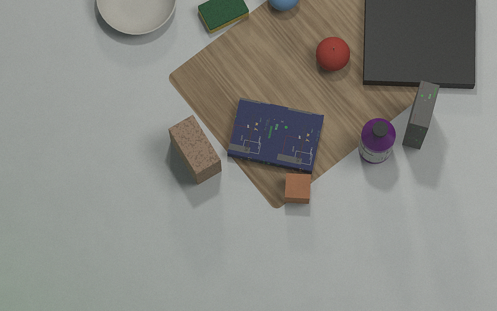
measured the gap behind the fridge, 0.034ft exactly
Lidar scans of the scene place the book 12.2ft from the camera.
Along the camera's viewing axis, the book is 12.2ft out.
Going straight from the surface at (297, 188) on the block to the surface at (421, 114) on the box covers 1.1ft.
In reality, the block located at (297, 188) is 0.2ft wide.
